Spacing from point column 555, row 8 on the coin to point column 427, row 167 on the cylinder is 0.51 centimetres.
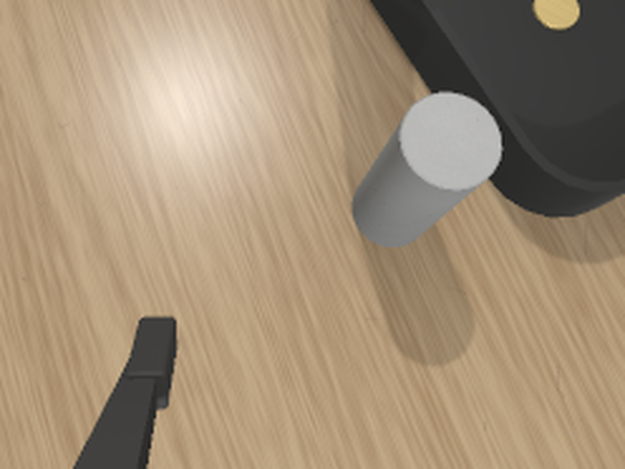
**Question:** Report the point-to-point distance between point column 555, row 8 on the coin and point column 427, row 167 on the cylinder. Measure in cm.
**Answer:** It looks closer to 15.1 centimetres, so I'd double-check that 0.51 centimetres.

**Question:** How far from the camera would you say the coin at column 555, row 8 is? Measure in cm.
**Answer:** Approximately 33.1 centimetres

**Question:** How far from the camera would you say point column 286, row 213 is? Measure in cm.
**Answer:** Approximately 30.2 centimetres

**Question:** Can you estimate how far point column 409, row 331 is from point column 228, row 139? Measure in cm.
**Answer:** Approximately 10.2 centimetres

